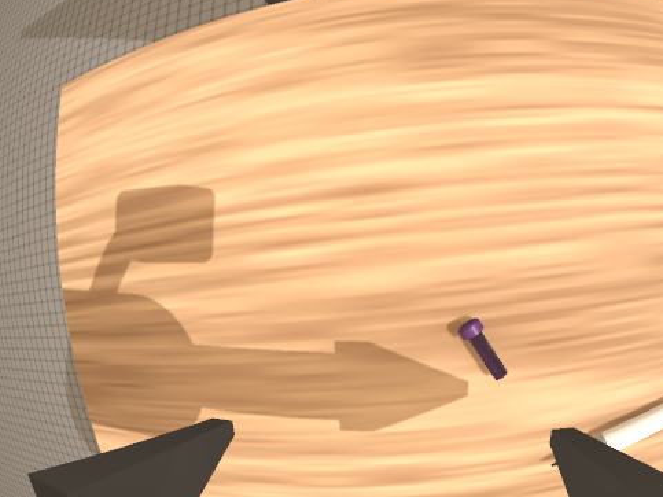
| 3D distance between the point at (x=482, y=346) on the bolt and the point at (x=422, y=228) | 5 centimetres |
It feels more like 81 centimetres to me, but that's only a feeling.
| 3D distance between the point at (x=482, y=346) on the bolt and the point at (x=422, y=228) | 5 centimetres |
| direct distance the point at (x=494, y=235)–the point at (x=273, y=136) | 9.6 centimetres |
